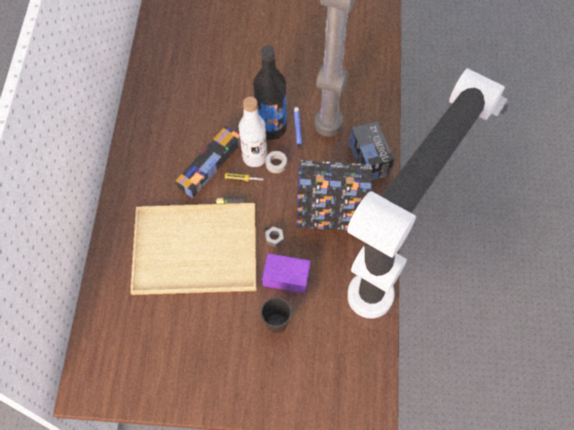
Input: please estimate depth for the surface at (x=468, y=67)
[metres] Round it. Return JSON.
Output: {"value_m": 2.7}
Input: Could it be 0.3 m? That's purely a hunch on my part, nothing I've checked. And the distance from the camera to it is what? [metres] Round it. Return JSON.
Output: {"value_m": 2.7}
